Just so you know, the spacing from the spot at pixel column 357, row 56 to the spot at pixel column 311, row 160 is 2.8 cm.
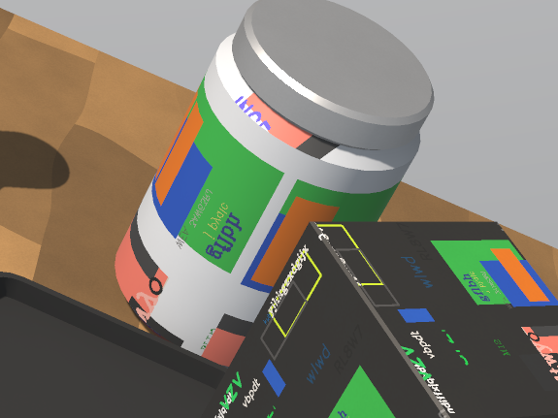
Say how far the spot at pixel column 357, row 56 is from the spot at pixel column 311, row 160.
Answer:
2.8 cm.
